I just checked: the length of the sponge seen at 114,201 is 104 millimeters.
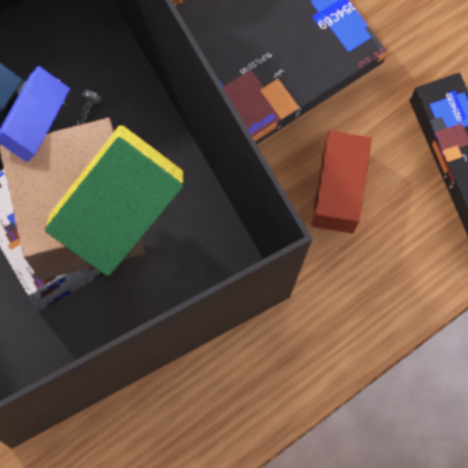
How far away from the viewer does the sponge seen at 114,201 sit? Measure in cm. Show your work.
Real span = 10.4 cm (given)
Edges: (75, 252), (155, 151)
Span in the image = √((155 − 75)² + (252 − 151)²) = 129 px
Focal length ≈ 1250 px
Depth = focal length × real span / span in the image = 1250 × 10.4 / 129 = 100.8 cm
